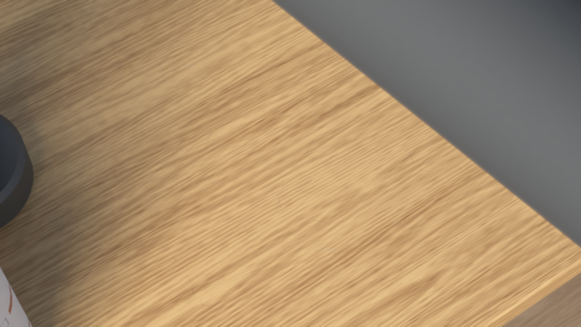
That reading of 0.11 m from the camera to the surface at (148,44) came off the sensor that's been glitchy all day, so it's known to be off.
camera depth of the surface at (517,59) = 0.264 m.
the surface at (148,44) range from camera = 0.811 m.
